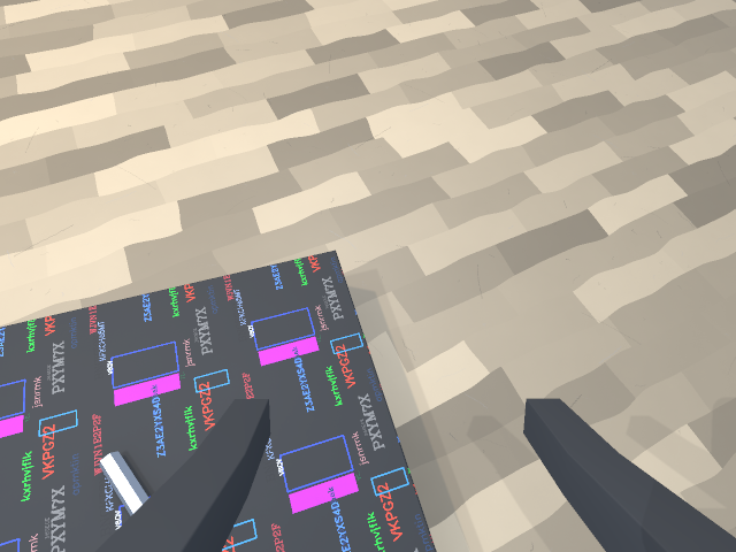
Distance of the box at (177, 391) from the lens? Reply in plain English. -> Measured from the camera, the box at (177, 391) is 225 mm away.
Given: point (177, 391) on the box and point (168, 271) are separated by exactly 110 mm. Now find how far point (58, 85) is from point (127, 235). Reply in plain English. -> A straight line from point (127, 235) to point (58, 85) would be 180 mm long.
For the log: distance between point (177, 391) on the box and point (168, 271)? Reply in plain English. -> The direct distance between point (177, 391) on the box and point (168, 271) works out to 110 mm.
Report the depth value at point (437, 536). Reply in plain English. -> Seen from the camera, point (437, 536) lies at a depth of 244 mm.
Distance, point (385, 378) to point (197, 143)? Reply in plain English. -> Measured in 3D, the distance from point (385, 378) to point (197, 143) is 245 mm.
